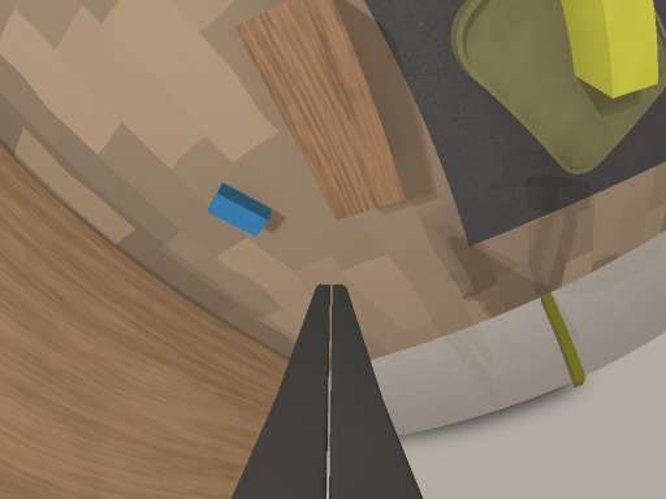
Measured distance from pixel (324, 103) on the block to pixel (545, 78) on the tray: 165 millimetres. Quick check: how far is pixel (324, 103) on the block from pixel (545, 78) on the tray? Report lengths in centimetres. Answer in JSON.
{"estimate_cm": 16.5}

